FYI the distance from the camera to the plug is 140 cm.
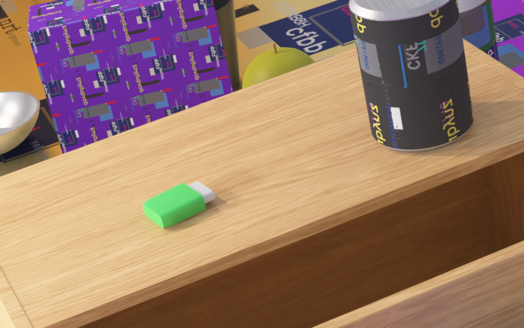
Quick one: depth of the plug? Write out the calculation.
Distance ≈ 140.0 cm (from the question)
So the depth is 140.0 cm.
